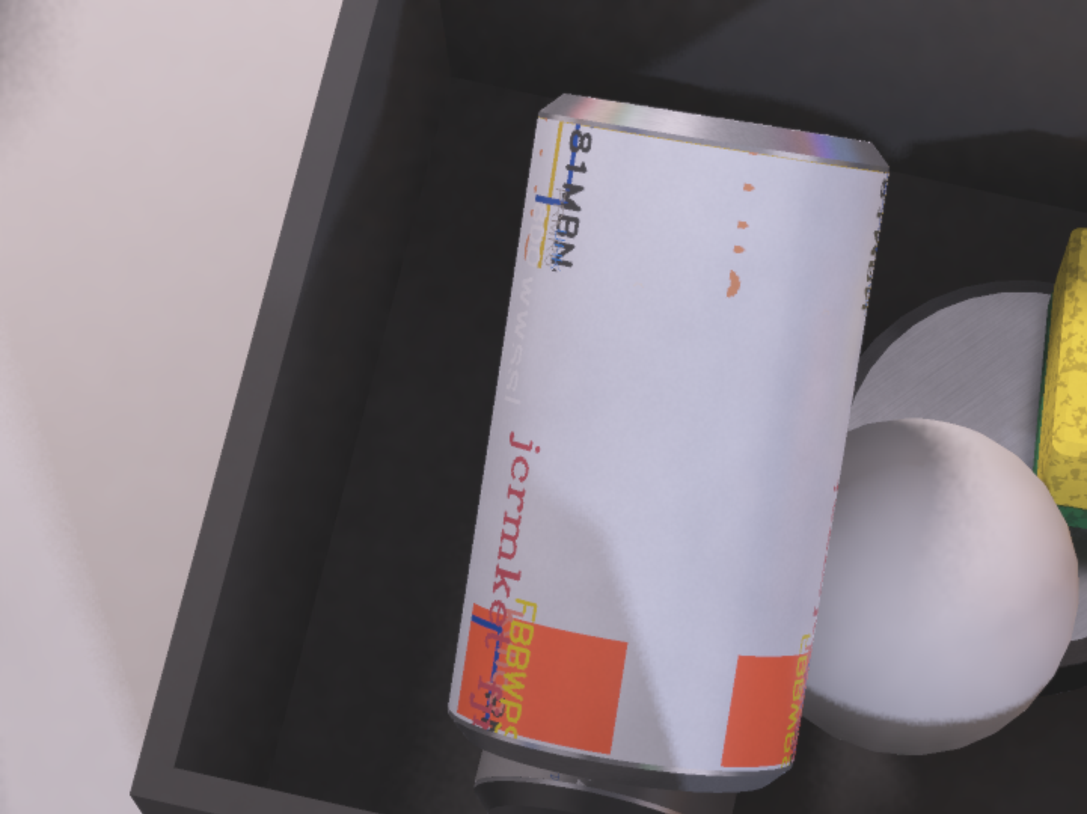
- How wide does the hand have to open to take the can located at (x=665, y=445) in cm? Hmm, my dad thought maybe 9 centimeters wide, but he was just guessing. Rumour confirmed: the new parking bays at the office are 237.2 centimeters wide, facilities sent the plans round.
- 6.5 centimeters.
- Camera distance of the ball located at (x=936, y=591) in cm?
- 77.1 centimeters.
